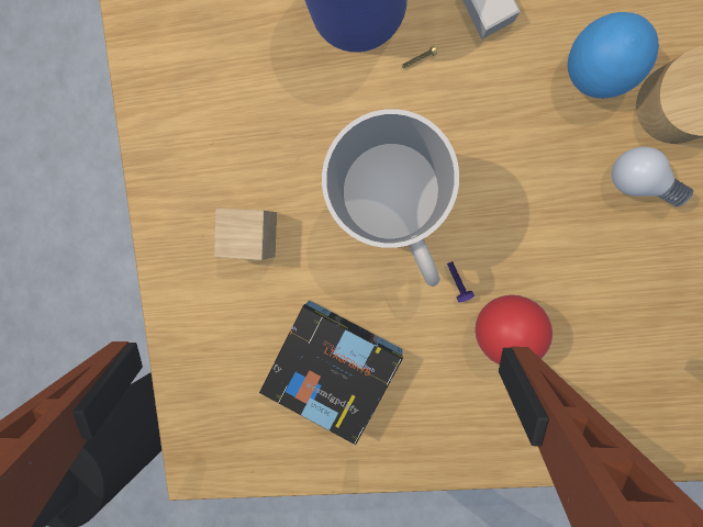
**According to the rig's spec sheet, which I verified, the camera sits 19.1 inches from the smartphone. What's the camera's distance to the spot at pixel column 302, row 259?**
Close to 14.8 inches.

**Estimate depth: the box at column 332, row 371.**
The camera is 13.8 inches from the box at column 332, row 371.

